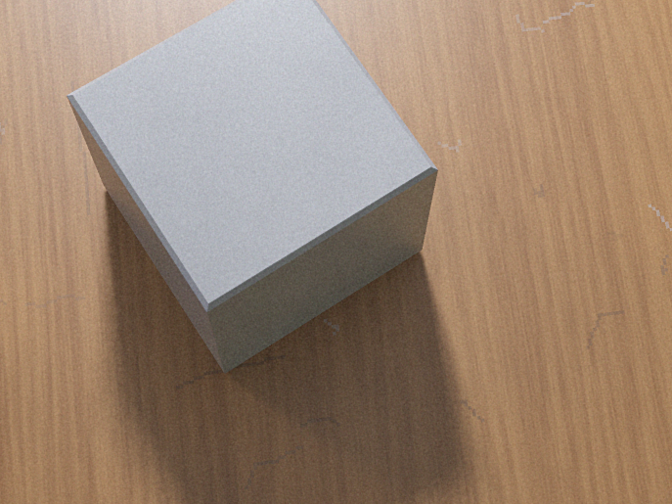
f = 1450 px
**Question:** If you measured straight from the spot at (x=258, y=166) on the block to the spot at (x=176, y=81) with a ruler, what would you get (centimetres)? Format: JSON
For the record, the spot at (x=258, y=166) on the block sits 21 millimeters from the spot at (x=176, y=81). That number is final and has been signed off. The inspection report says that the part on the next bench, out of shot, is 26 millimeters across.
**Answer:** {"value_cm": 2.1}

